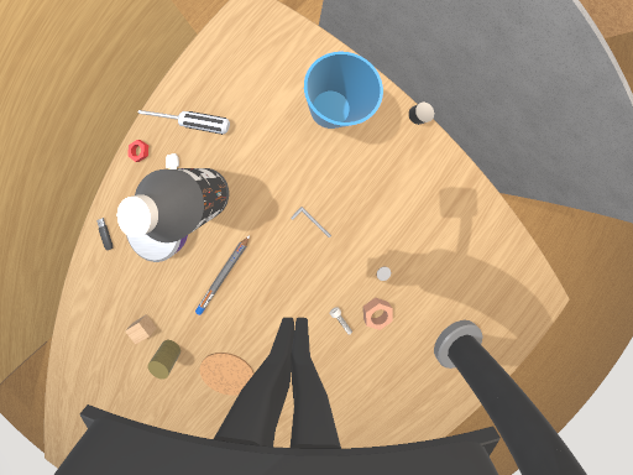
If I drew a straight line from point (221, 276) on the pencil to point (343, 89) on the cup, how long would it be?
28.3 centimeters
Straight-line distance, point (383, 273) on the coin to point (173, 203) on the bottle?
28.7 centimeters
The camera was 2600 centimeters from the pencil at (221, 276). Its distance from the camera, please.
It looks closer to 36.7 centimeters, so I'd double-check that 2600 centimeters.
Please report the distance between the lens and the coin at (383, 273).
39.2 centimeters
